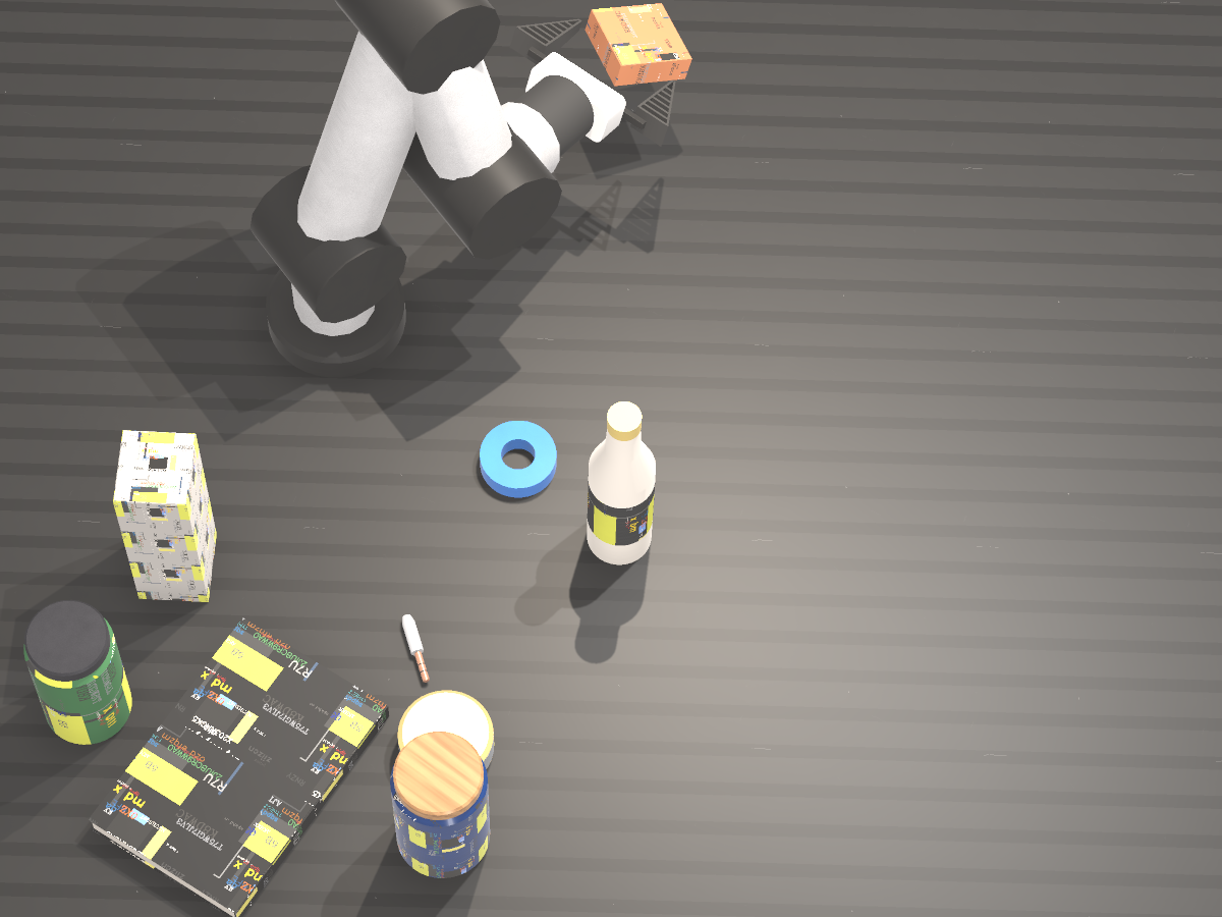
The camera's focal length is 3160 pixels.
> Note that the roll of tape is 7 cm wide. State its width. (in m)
0.07 m
